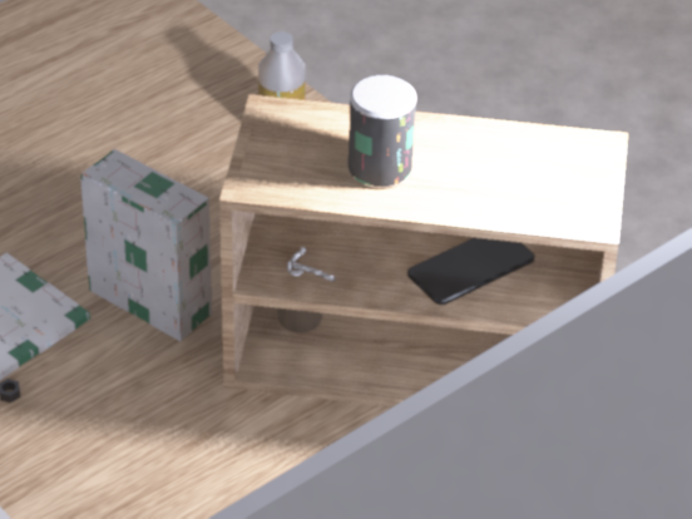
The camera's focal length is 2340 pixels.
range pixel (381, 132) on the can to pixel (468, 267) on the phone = 0.25 metres
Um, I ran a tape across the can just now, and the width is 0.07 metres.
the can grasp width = 0.07 metres
